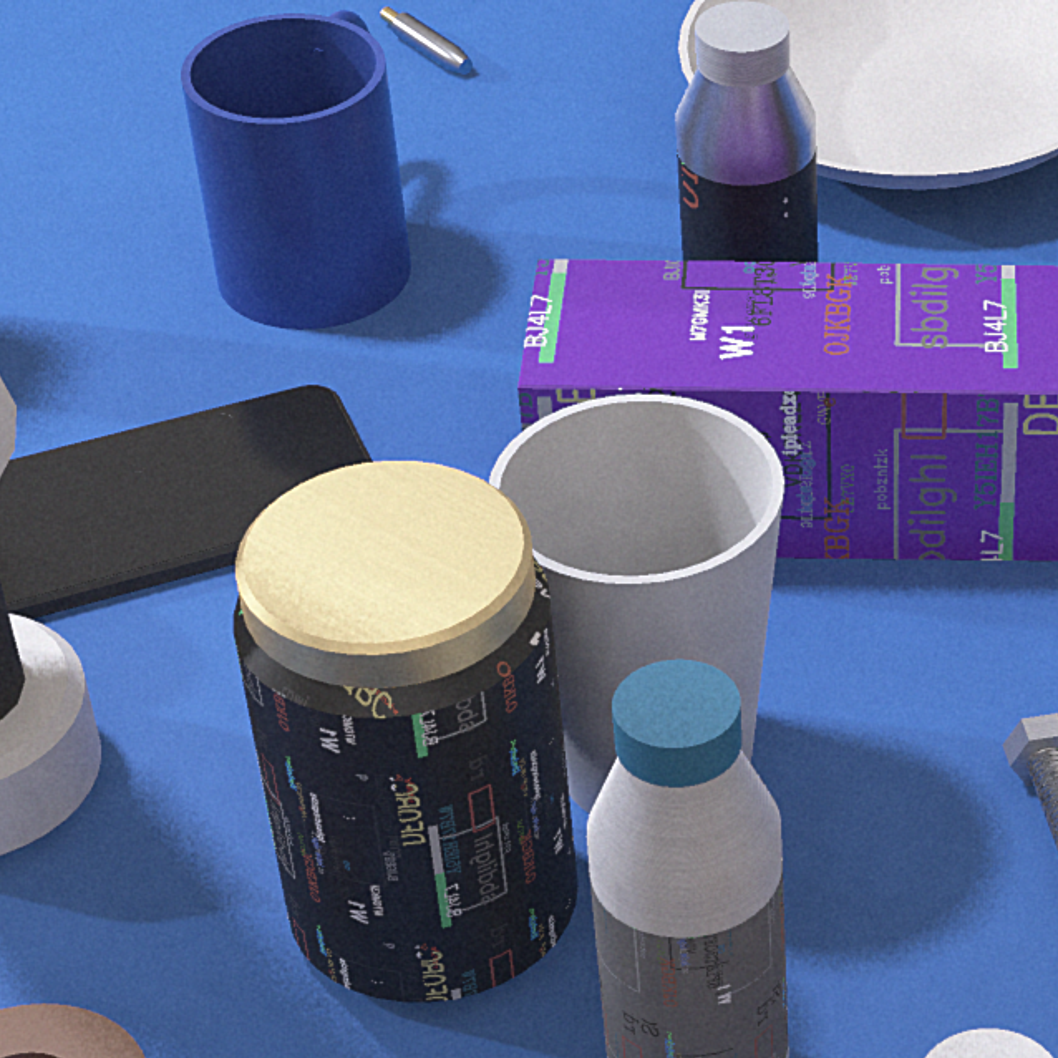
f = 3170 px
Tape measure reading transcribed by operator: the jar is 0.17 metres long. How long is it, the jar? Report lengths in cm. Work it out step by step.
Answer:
Physical size ≈ 17.0 cm, as given
No estimate is needed, so the answer is 17.0 cm.
